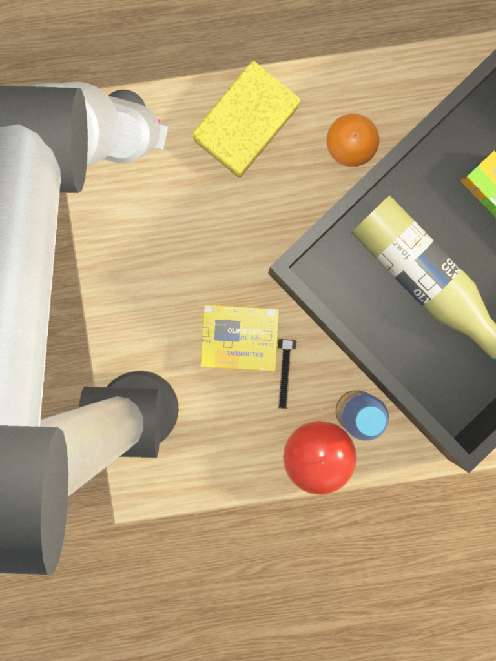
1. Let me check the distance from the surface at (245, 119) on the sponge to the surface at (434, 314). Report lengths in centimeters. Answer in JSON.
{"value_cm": 30.6}
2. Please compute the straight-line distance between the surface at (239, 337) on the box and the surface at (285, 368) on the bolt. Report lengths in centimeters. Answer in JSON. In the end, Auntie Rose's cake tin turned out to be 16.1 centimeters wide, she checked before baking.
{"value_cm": 6.5}
